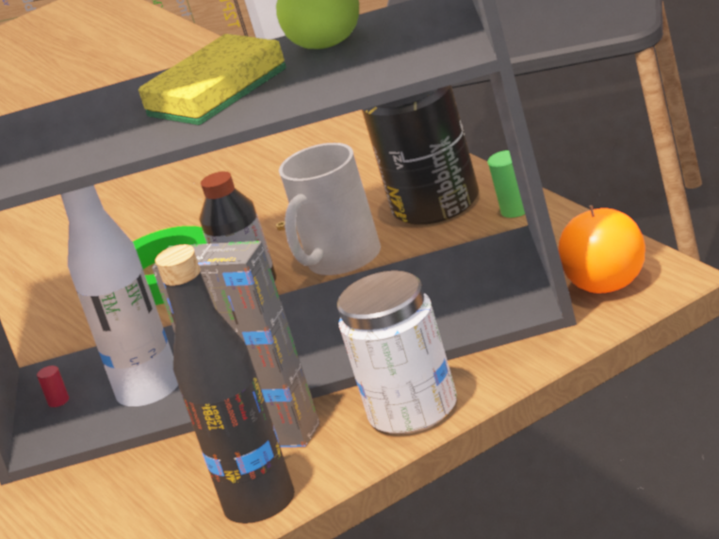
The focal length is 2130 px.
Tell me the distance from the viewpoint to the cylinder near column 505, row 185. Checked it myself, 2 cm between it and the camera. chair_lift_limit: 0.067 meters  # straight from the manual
It looks closer to 2.02 meters, so I'd double-check that 2 cm.
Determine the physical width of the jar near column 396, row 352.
0.07 meters
